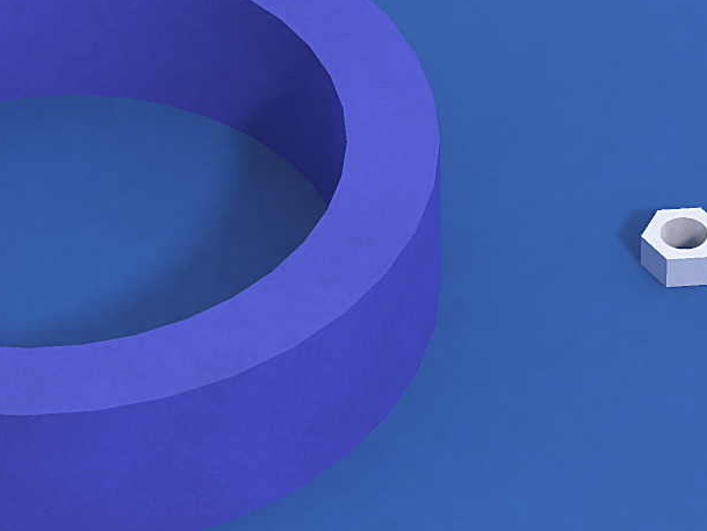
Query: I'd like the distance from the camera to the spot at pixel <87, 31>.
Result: 68 centimetres
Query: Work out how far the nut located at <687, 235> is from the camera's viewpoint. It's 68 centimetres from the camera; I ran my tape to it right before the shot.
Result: 68 centimetres
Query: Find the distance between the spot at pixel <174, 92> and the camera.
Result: 70 centimetres
